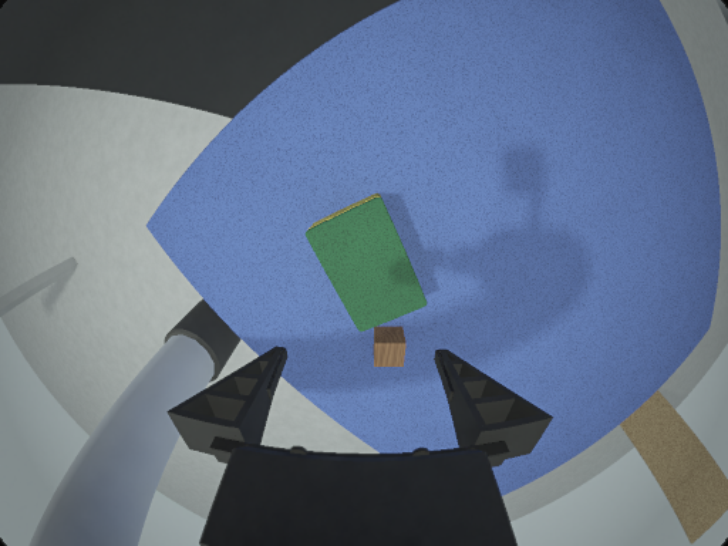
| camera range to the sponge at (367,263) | 0.237 metres |
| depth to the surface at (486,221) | 0.26 metres |
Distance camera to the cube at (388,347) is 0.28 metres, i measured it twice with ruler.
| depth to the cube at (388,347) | 0.28 metres |
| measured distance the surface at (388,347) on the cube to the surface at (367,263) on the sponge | 0.097 metres |
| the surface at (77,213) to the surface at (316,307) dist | 1.71 metres |
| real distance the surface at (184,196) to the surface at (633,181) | 0.553 metres |
